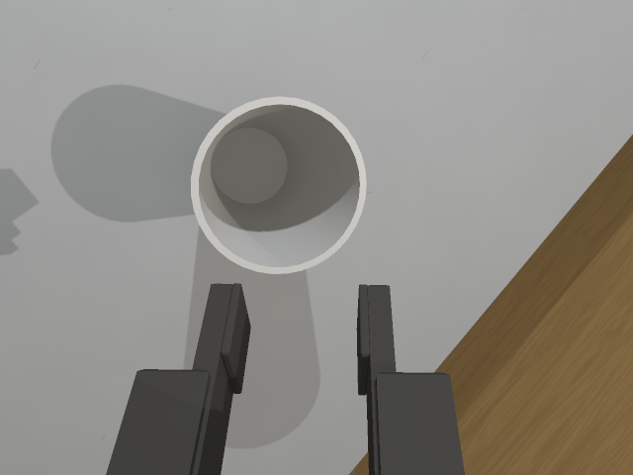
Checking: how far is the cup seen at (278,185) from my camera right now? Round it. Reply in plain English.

Seen from the camera, the cup seen at (278,185) lies at a depth of 0.32 meters.

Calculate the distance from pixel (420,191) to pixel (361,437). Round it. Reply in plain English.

Pixel (420,191) and pixel (361,437) are 0.18 meters apart.

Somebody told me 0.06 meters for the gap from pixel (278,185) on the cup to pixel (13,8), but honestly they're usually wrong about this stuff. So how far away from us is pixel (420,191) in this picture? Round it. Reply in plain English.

Measured from the camera, pixel (420,191) is 0.35 meters away.

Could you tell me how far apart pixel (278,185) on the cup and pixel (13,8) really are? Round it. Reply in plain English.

The vector from pixel (278,185) on the cup to pixel (13,8) has a length of 0.16 meters.

